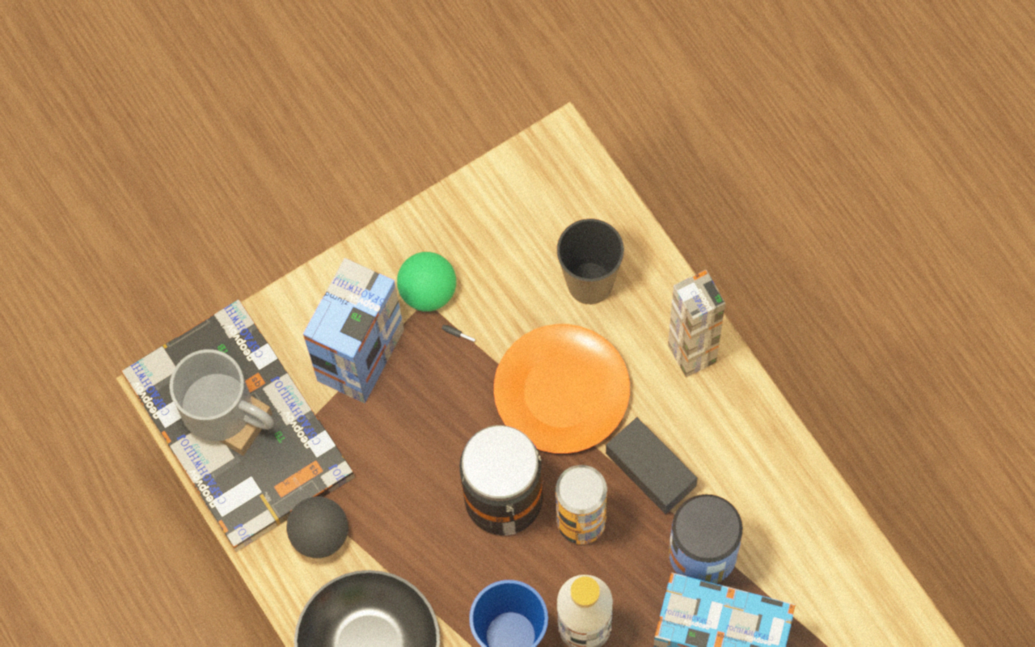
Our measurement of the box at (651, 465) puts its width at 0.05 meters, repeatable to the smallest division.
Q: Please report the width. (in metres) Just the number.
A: 0.05
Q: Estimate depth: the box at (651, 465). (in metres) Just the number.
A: 2.72
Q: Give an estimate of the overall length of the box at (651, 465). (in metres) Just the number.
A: 0.1
